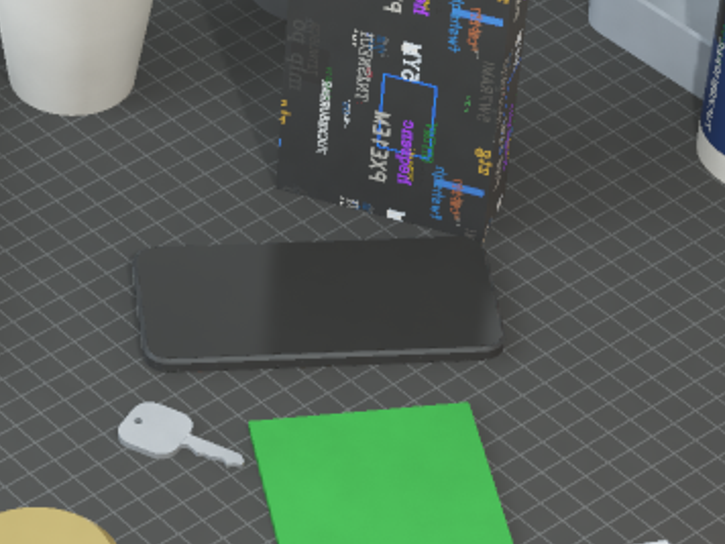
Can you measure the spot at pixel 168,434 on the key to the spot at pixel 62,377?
0.06 m
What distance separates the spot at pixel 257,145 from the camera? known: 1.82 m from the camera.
1.82 m
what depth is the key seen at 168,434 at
1.66 m
